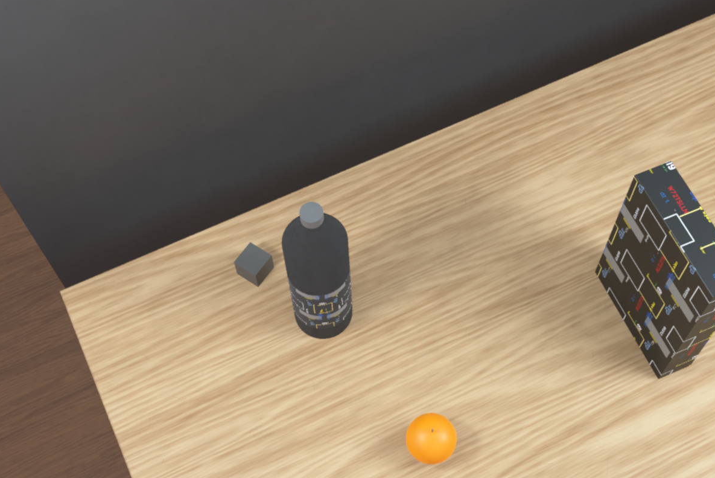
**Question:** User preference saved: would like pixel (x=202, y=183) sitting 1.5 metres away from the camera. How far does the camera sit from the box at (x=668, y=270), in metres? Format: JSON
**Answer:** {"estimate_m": 1.37}

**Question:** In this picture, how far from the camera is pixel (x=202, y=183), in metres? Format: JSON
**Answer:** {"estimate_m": 1.78}

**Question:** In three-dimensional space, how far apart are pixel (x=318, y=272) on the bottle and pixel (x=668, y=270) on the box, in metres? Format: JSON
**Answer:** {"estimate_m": 0.46}

